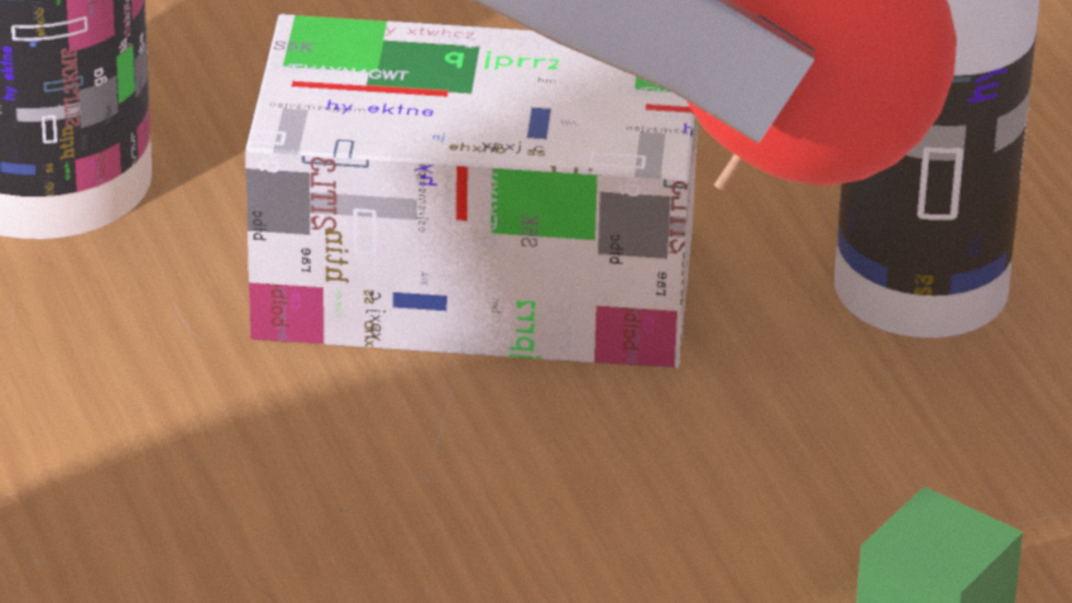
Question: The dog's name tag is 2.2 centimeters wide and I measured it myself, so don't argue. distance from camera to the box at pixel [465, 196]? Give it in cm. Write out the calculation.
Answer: True span ≈ 12.4 cm
Opposite edges: (246, 175), (693, 205)
Apparent span = √((693 - 246)² + (205 - 175)²) = 448 px
Focal length ≈ 4330 px
Distance = focal length × true span / apparent span = 4330 × 12.4 / 448 = 119.8 cm
